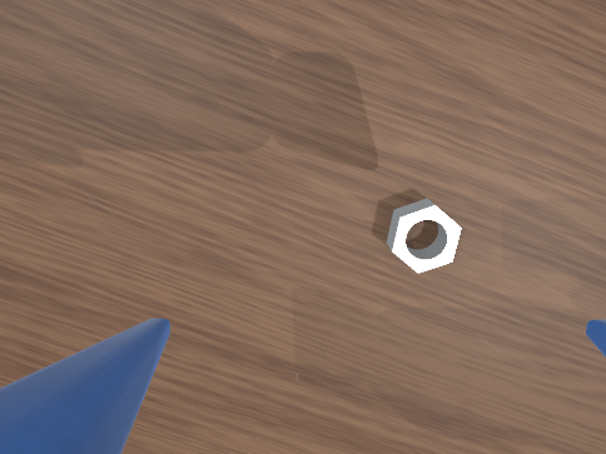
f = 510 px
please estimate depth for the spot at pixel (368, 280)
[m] 0.225 m.
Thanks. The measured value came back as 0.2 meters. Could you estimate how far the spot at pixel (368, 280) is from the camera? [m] 0.2 m.
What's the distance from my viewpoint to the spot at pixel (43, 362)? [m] 0.208 m.
